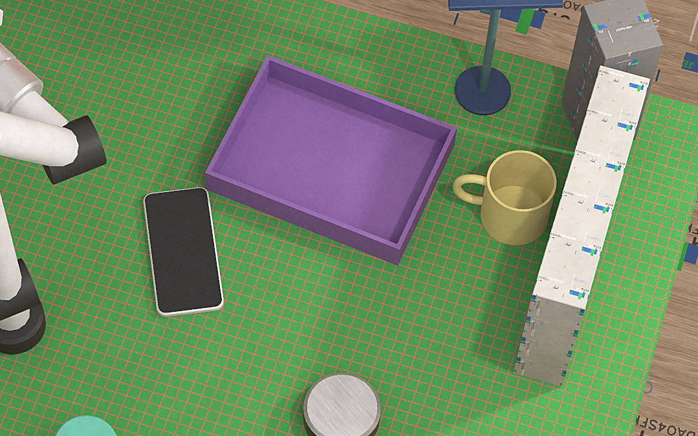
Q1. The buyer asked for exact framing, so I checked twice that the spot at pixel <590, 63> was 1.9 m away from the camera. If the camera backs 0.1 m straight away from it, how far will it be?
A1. 2 m

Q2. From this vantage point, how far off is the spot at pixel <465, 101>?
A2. ~2.01 m

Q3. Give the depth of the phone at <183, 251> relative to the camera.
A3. ~1.93 m

